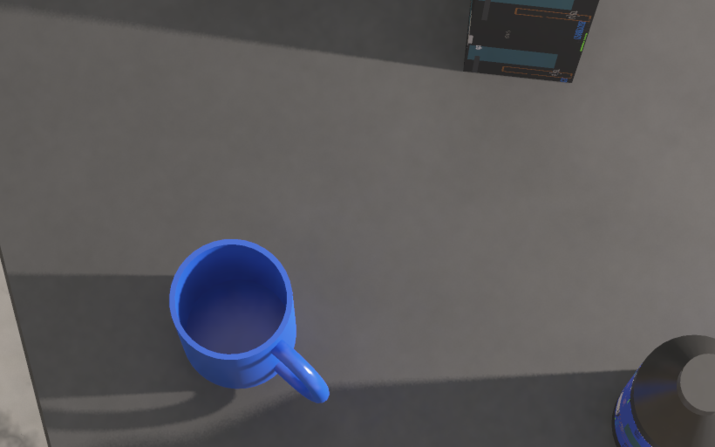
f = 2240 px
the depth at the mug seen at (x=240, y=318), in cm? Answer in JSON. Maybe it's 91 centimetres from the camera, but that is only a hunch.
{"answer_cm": 129.5}
